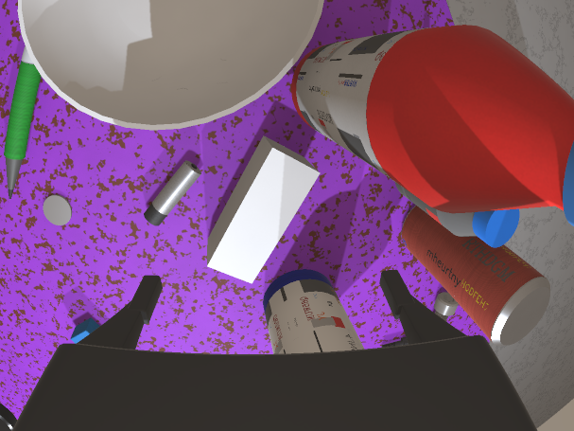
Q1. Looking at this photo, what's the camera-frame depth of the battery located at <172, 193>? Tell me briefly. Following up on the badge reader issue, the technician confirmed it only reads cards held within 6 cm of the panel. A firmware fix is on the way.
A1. 22 cm from the camera.

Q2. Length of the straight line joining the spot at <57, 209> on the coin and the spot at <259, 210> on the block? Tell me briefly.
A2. Looks like 16 cm.

